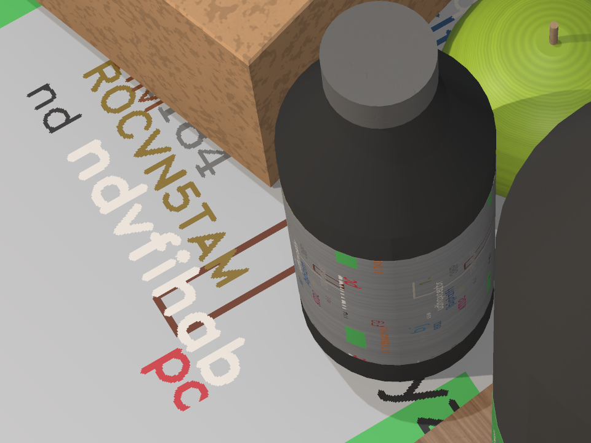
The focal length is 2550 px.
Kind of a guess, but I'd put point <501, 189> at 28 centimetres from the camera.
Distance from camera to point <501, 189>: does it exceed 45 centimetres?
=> Yes.
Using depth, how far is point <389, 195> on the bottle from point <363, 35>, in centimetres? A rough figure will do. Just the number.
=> 5
